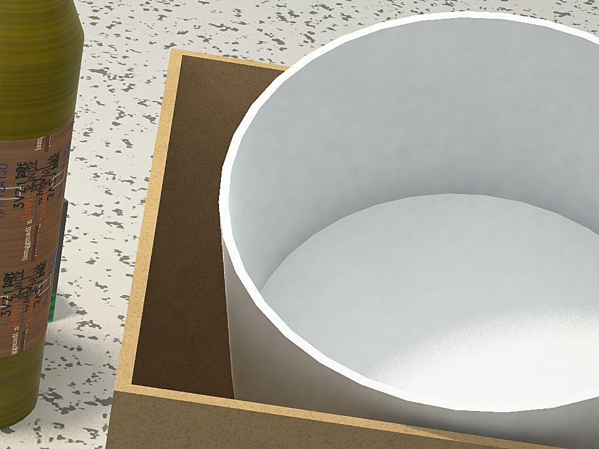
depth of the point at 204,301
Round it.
0.96 m.
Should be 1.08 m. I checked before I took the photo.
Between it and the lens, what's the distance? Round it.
1.08 m.
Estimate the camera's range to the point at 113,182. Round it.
1.45 m.
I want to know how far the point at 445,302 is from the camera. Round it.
0.93 m.
